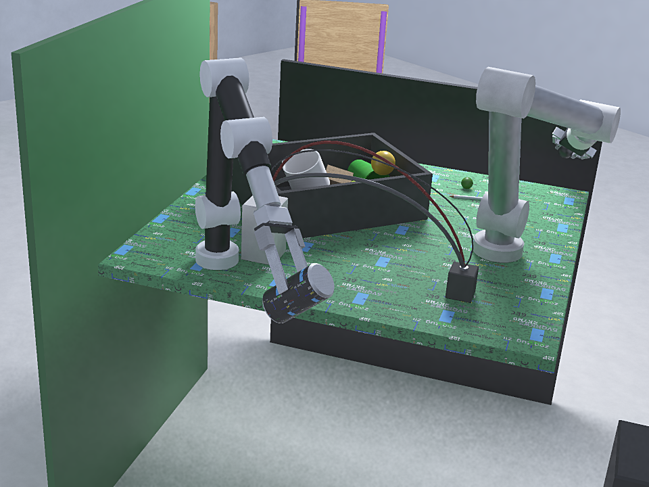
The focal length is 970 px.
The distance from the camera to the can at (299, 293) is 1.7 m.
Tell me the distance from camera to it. 1.7 m
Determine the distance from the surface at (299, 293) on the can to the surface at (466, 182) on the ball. 1.01 m
